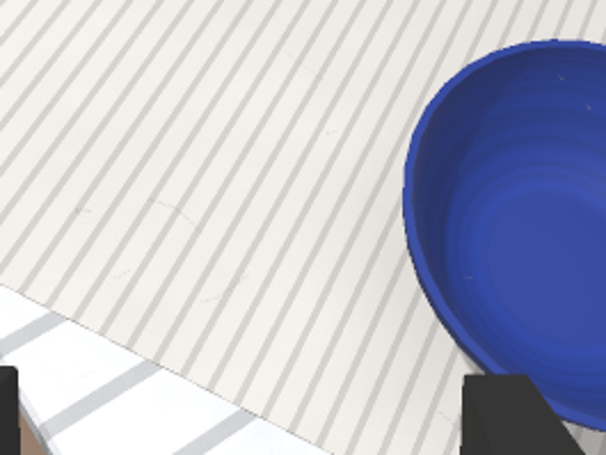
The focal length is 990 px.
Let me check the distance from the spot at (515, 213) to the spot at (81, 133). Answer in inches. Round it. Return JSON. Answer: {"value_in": 6}
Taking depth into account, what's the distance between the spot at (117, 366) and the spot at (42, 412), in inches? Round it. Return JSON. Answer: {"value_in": 1}
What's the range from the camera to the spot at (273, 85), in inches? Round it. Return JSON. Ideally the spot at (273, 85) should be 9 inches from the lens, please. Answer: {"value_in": 14}
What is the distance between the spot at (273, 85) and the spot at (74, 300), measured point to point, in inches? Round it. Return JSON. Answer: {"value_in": 4}
